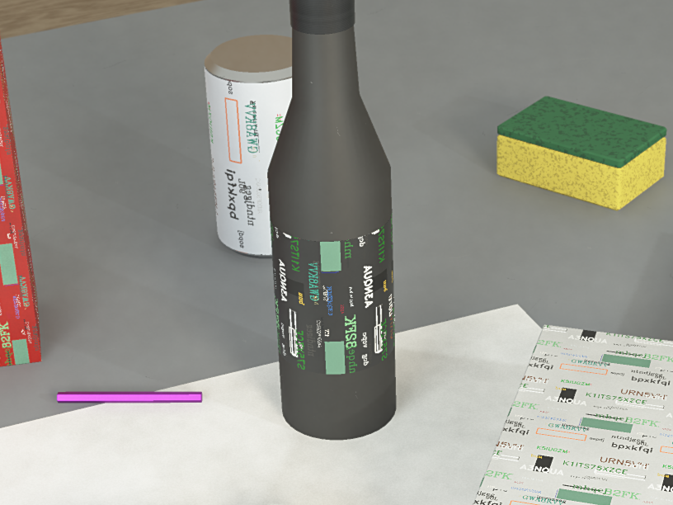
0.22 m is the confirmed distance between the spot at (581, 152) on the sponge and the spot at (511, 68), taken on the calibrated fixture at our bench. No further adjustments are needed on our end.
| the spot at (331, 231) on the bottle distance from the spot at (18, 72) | 0.56 m |
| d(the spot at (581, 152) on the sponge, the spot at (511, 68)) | 0.22 m |
